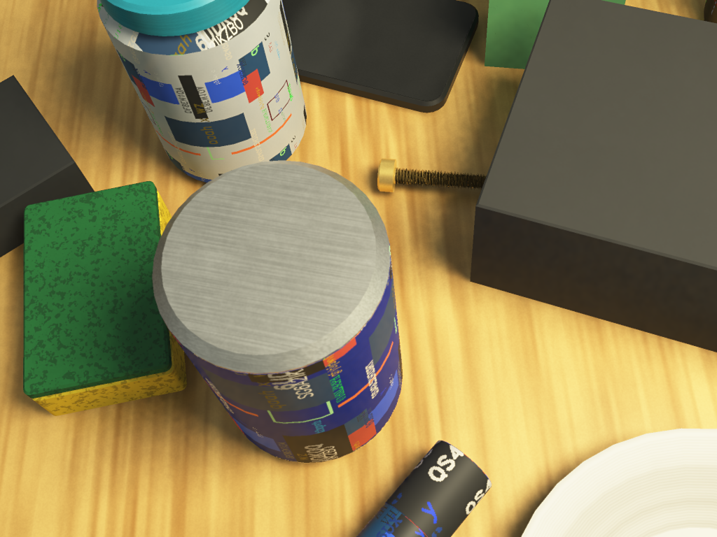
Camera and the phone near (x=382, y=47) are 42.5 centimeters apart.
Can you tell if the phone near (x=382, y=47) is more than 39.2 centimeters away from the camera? Yes.
